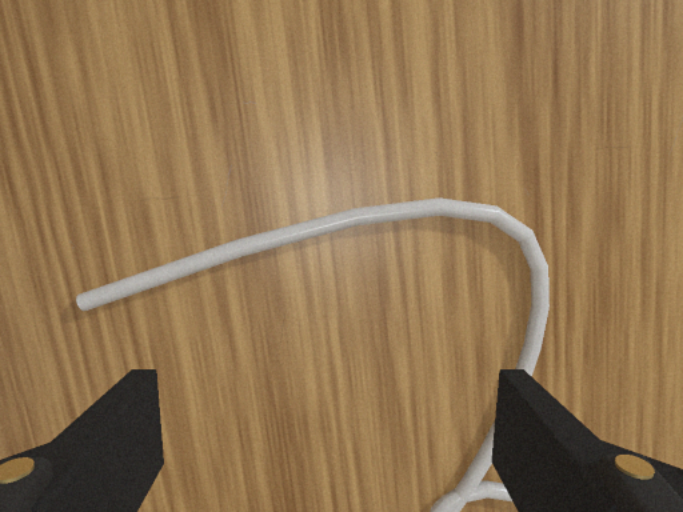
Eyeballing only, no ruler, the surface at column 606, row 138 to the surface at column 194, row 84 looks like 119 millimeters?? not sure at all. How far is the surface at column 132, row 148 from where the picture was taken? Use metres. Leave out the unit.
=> 0.153
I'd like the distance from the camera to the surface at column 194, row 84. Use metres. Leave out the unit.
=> 0.151
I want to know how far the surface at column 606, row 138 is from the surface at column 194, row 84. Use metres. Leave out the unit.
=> 0.145
